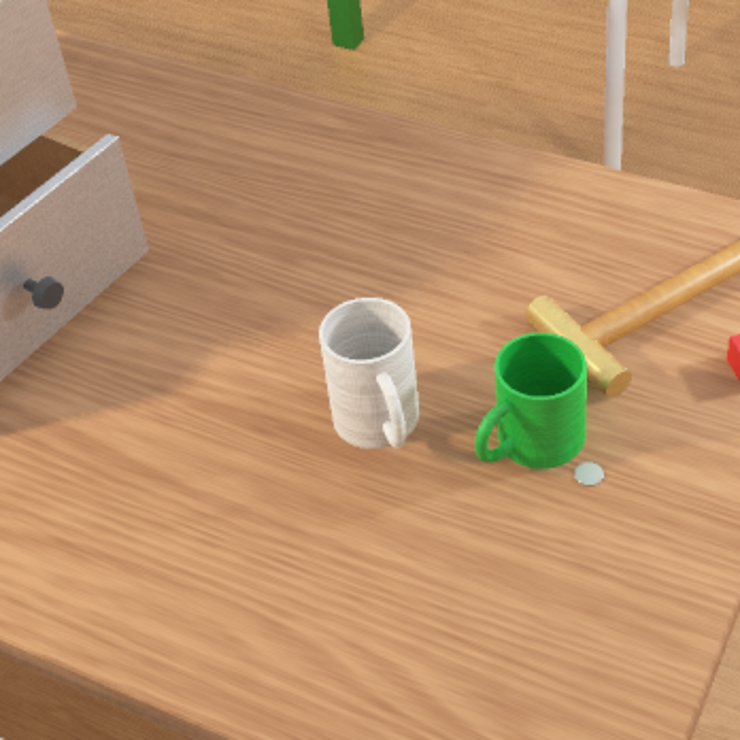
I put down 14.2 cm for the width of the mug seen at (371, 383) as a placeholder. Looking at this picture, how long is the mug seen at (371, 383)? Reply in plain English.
Somewhere around 12 cm.
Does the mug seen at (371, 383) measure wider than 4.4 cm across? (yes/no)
Yes.
